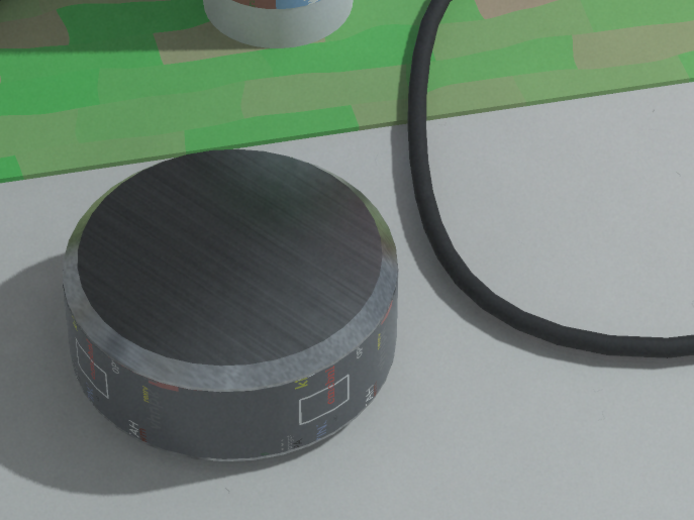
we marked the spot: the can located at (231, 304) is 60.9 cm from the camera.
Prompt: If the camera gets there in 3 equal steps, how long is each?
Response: 20.3 cm.

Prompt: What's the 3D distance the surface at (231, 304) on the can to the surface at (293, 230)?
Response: 2.9 cm.

